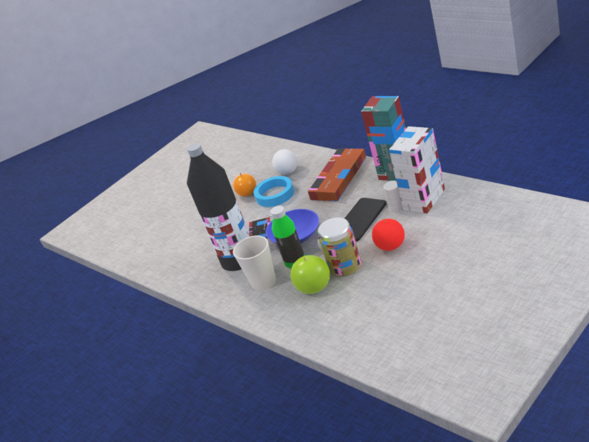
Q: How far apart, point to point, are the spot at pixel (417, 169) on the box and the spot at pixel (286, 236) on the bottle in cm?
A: Approx. 32 centimeters
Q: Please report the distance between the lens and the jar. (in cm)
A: Approx. 167 centimeters
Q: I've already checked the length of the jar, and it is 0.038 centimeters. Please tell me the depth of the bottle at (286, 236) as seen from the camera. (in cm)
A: Approx. 174 centimeters
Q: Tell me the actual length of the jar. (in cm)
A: It looks closer to 12 centimeters, so I'd double-check that 0.038 centimeters.
